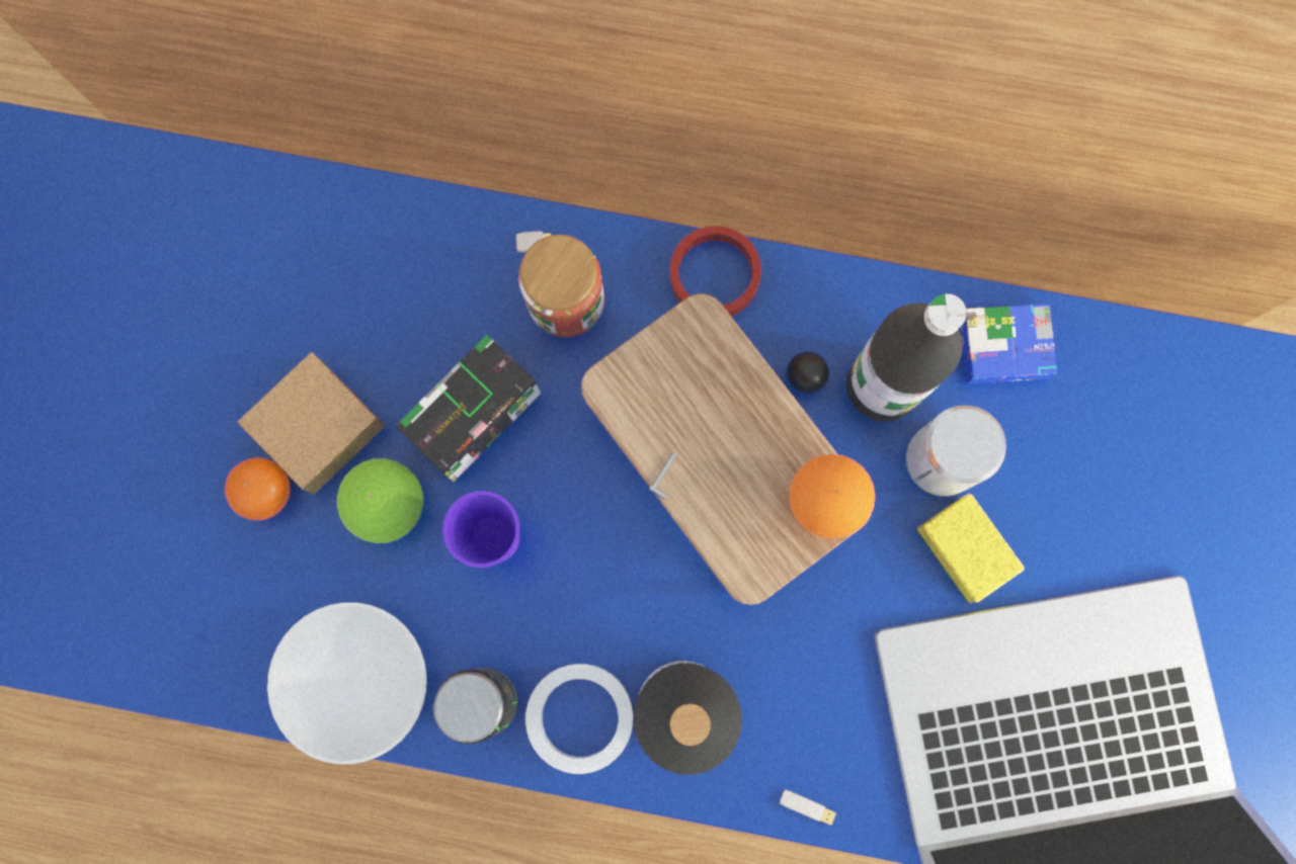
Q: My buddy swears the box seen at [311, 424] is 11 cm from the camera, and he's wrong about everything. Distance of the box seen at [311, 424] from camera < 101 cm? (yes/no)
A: No.
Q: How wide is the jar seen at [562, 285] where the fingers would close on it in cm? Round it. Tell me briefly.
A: Roughly 7 cm.
